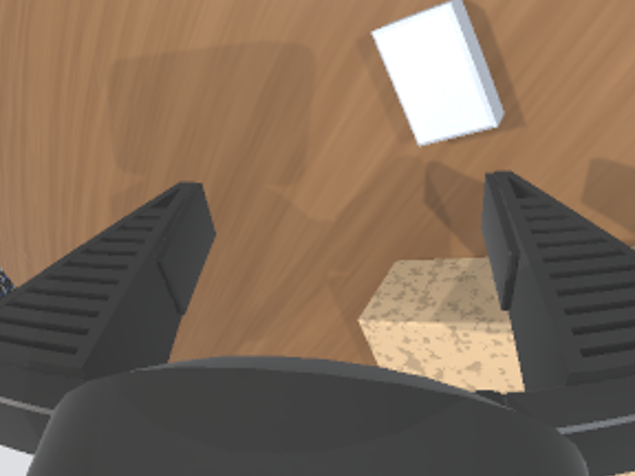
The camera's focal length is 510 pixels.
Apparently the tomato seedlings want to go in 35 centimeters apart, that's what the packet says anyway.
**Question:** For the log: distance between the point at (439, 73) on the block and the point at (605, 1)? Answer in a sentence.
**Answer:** A string stretched from the point at (439, 73) on the block to the point at (605, 1) would measure 4 centimeters.

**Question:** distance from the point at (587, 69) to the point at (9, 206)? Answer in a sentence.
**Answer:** The vector from the point at (587, 69) to the point at (9, 206) has a length of 33.7 centimeters.

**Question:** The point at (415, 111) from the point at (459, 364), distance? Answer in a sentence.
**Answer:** The 3D distance between the point at (415, 111) and the point at (459, 364) comes to 6.5 centimeters.

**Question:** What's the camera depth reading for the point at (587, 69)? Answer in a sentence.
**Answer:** The camera is separated from the point at (587, 69) by 9.6 centimeters.

